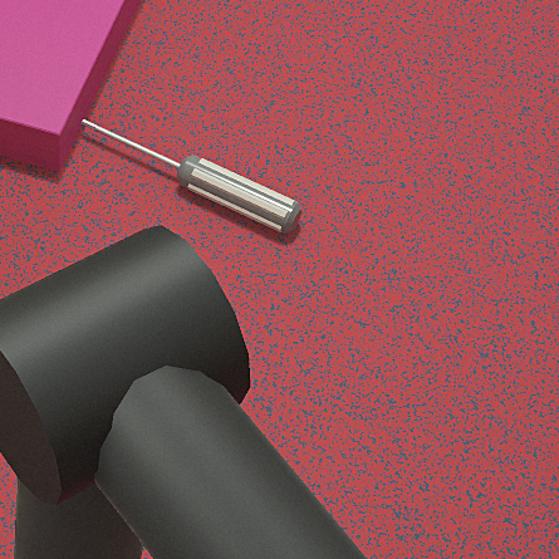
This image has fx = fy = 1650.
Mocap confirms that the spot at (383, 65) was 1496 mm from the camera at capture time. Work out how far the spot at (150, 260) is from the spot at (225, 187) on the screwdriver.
approx. 746 mm
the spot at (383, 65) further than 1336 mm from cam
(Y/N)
Y
